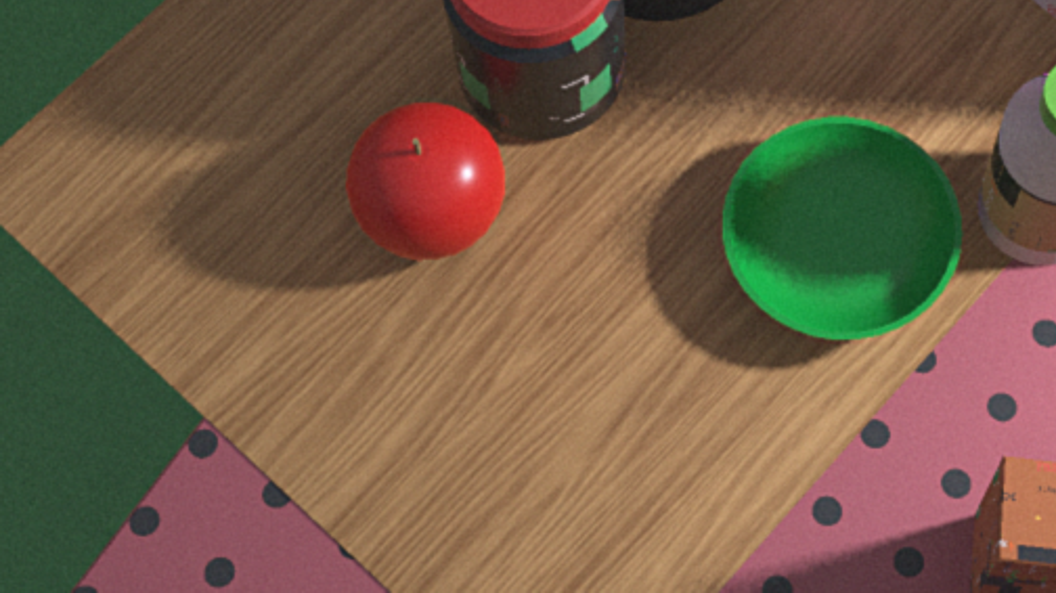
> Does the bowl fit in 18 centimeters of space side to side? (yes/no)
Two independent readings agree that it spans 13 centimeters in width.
yes
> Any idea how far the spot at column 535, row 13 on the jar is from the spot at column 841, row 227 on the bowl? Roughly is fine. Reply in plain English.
Straight-line distance, the spot at column 535, row 13 on the jar to the spot at column 841, row 227 on the bowl: 22 centimeters.
